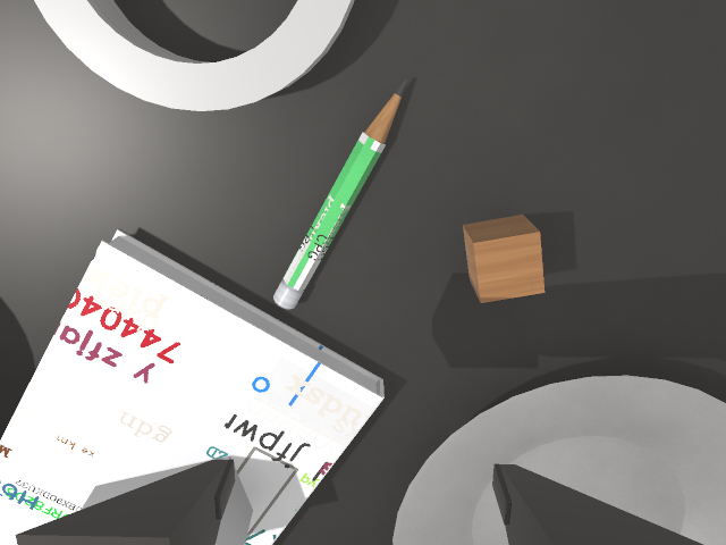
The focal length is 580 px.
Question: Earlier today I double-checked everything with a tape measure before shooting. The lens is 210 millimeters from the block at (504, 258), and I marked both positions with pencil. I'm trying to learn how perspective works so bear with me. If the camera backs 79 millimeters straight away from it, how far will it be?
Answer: 289 millimeters.

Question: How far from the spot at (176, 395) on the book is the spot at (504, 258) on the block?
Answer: Around 144 millimeters.

